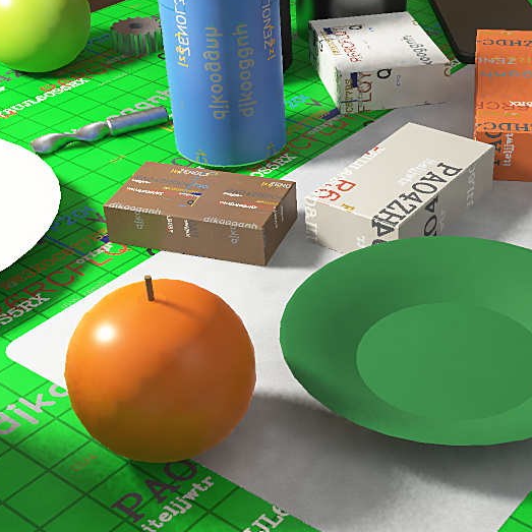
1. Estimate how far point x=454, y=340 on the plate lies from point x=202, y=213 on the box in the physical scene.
It's about 147 mm.
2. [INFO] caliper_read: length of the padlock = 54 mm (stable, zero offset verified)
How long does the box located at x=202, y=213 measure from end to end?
Somewhere around 94 mm.
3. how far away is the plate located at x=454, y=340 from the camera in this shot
Maybe 470 mm.
